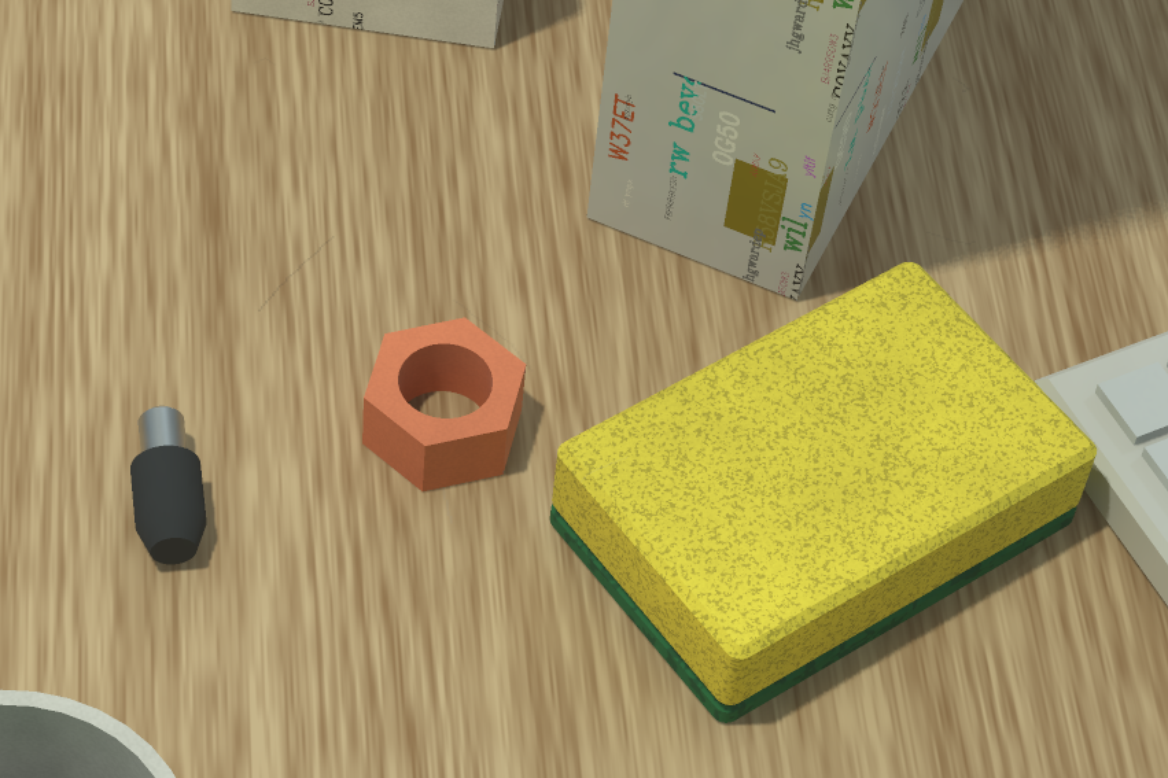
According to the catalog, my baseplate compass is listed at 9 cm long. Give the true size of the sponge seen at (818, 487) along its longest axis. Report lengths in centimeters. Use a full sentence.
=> The true length of the sponge seen at (818, 487), not its pixel size, is 10.2 cm.
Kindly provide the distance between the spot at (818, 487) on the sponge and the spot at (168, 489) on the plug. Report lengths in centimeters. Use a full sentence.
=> A string stretched from the spot at (818, 487) on the sponge to the spot at (168, 489) on the plug would measure 13.8 cm.
